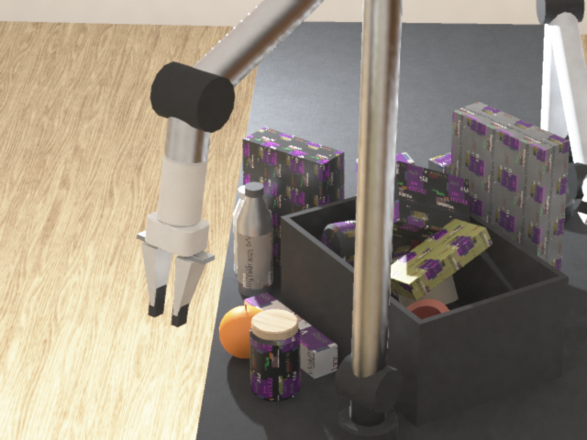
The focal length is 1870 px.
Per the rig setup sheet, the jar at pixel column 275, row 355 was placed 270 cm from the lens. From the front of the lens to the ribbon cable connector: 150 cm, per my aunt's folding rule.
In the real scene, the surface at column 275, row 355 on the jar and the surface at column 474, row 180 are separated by 48 cm, point to point.
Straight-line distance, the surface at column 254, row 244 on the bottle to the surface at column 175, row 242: 84 cm.
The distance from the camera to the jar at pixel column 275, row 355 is 270 cm.
